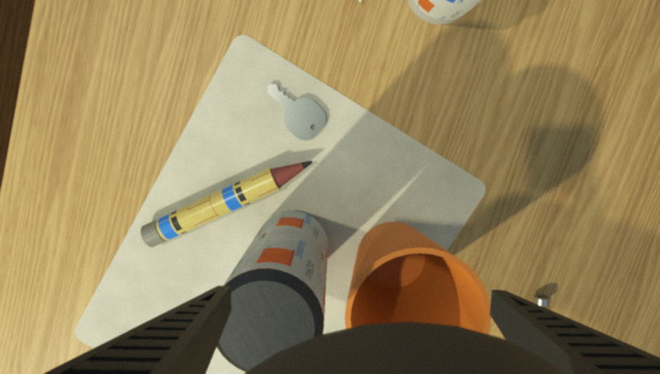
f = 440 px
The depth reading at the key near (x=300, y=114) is 315 millimetres.
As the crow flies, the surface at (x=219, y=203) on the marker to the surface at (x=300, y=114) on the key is 85 millimetres.
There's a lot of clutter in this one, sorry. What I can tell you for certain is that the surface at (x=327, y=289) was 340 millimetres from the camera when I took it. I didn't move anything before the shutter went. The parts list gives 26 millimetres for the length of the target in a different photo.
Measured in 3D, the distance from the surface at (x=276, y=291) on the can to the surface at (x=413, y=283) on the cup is 160 millimetres.
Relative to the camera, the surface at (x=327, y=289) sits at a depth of 340 millimetres.
